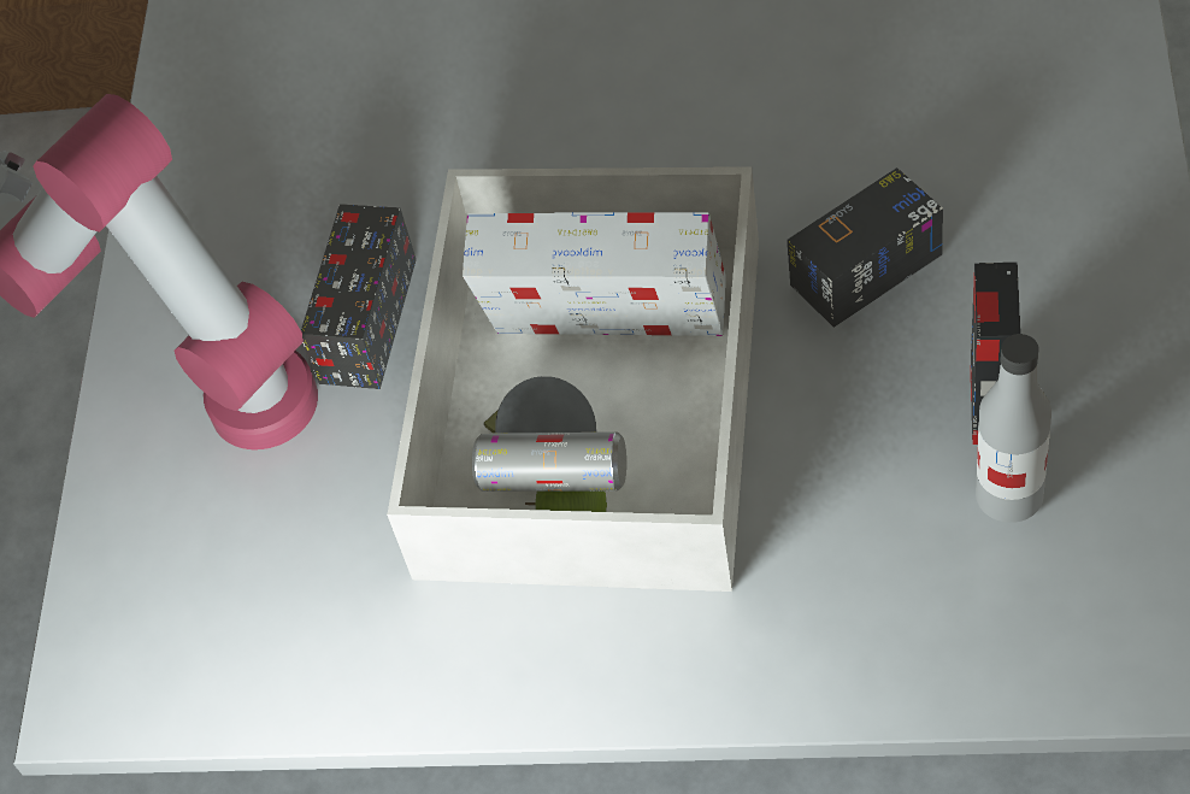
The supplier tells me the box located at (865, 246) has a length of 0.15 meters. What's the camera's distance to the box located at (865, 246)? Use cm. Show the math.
True size ~ 15.0 cm (your figure)
Opposite edges: (798, 291), (934, 200)
Size in pixels = sqrt((934 - 798)**2 + (291 - 200)**2) = 164 px
Focal length ~ 2160 px
Distance from the camera = focal length * true size / size in pixels = 2160 * 15.0 / 164 = 197.6 cm
